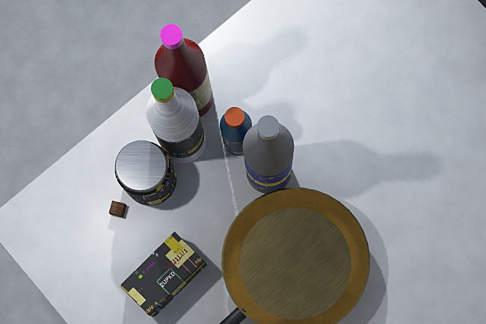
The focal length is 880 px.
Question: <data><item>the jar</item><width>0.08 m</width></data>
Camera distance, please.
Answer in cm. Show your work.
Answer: True size ≈ 8.0 cm (as stated)
Edge pixels: (121, 186), (169, 159)
Size in pixels = √((169 - 121)² + (186 - 159)²) = 55 px
Depth = focal length · true size / size in pixels = 880 · 8.0 / 55 = 128.0 cm
